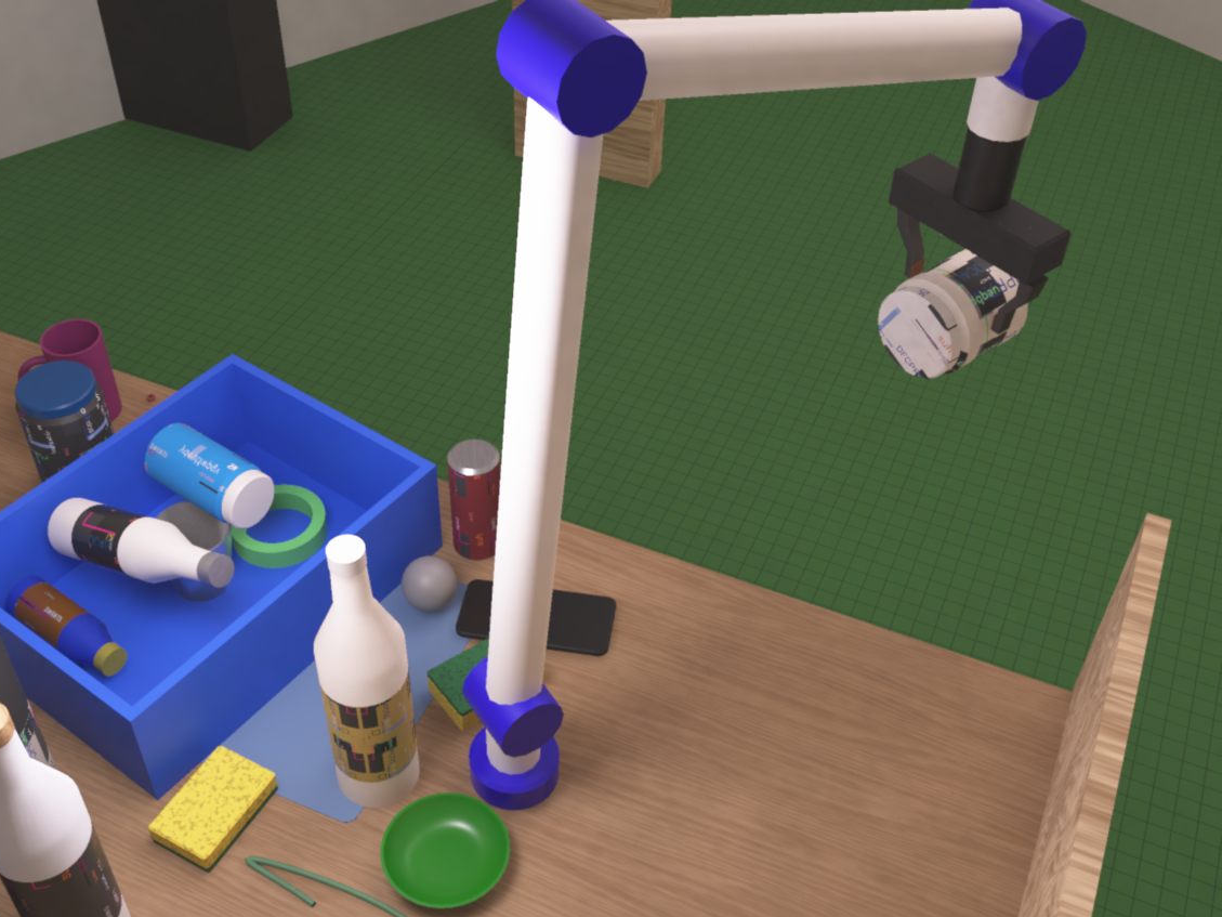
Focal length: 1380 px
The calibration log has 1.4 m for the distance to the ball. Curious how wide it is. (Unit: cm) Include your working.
Depth = 140.0 cm (as stated)
Edges: (402, 584), (456, 584)
Size in the image = 456 - 402 = 54 px
True size = depth × size in the image / focal length = 140.0 × 54 / 1380 = 5.5 cm
